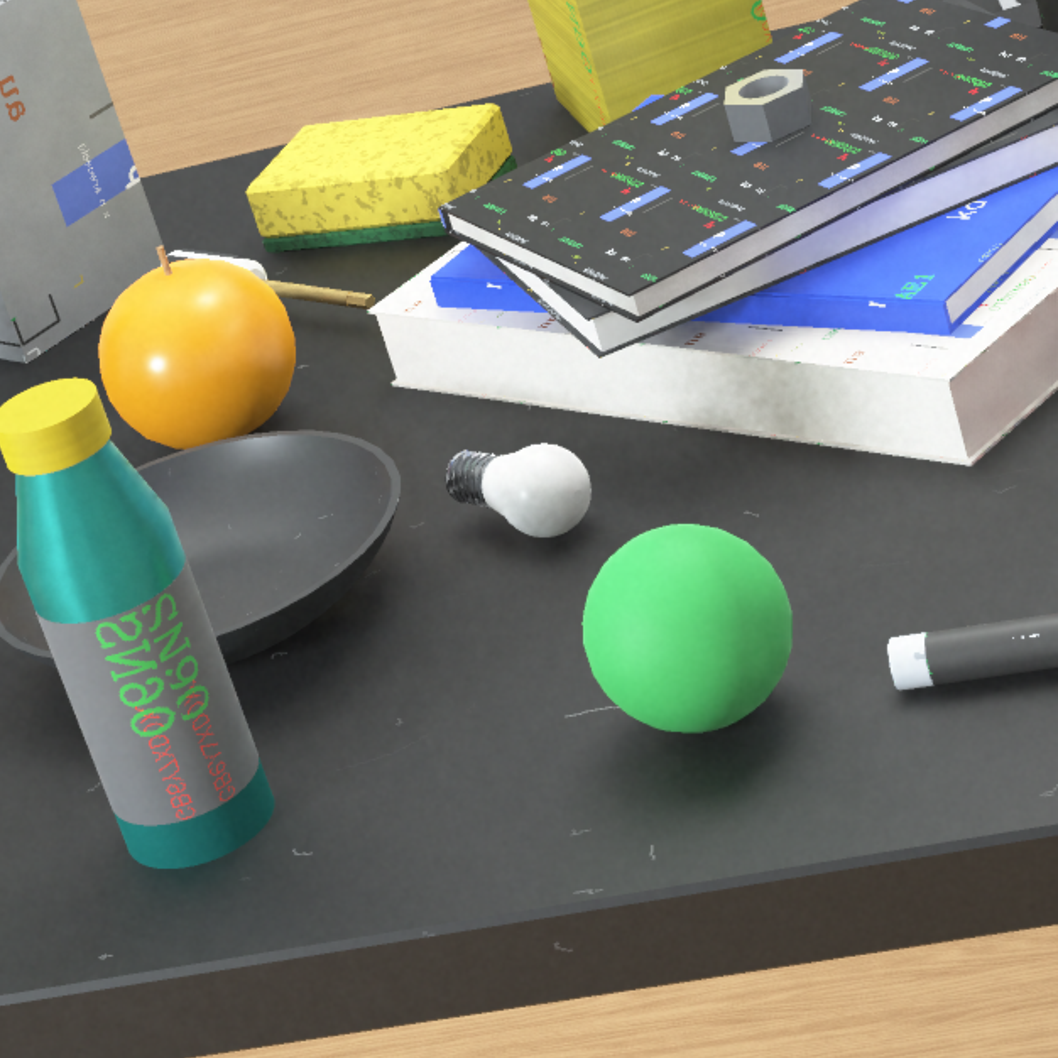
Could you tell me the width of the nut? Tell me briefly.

Looks like 2.6 cm.

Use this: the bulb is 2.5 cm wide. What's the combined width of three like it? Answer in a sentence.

Going by the figure you gave, it's 7.5 cm.

